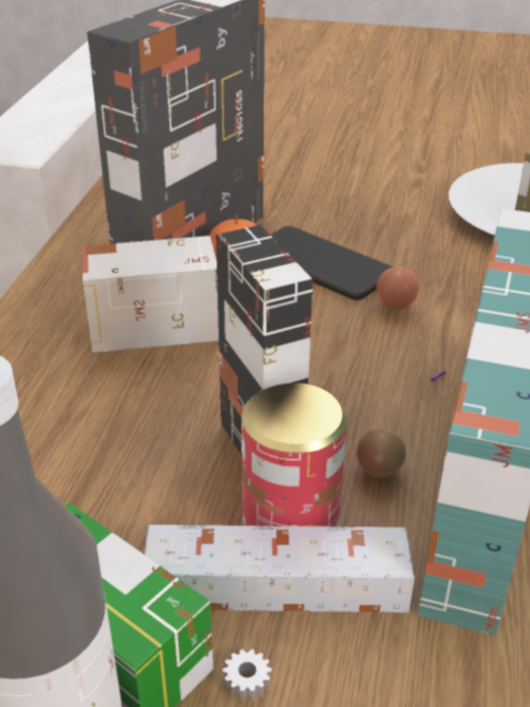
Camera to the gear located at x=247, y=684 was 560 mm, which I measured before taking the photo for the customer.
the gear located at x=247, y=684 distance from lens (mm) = 560
